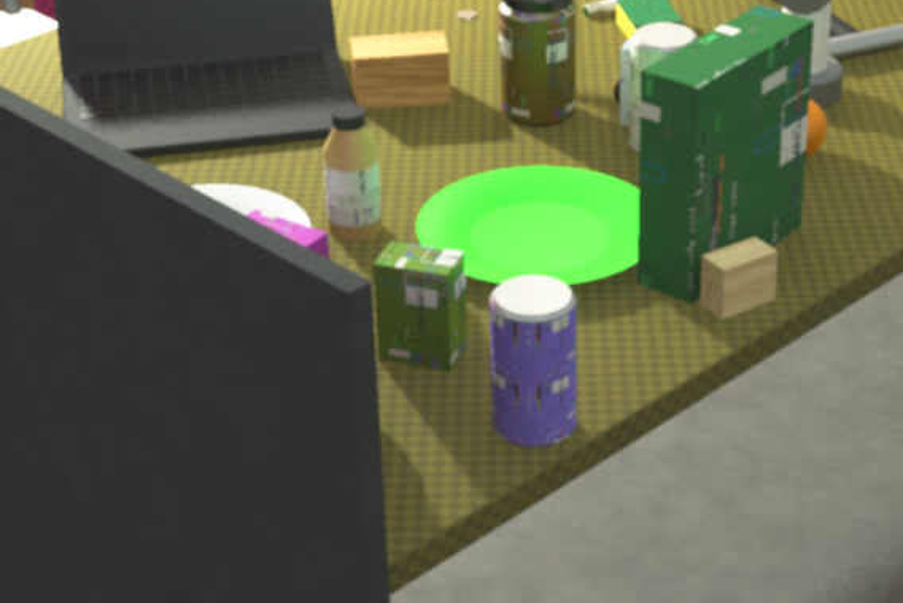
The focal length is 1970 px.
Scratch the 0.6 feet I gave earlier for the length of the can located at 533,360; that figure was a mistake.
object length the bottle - 0.4 feet
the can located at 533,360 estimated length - 0.4 feet
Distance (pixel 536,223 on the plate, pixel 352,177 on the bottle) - 0.6 feet
